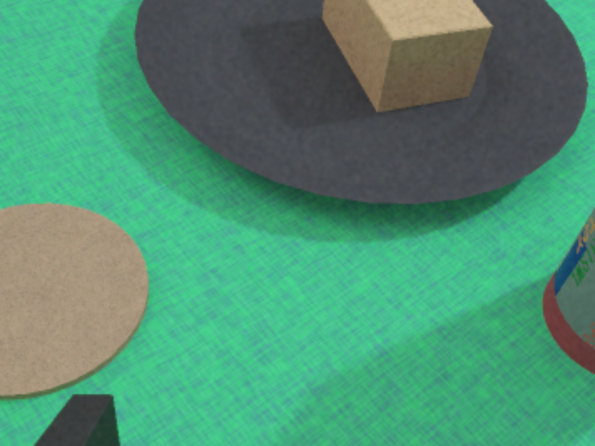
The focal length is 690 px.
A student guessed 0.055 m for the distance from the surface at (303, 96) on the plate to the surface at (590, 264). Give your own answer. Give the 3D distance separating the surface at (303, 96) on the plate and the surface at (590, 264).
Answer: 0.185 m
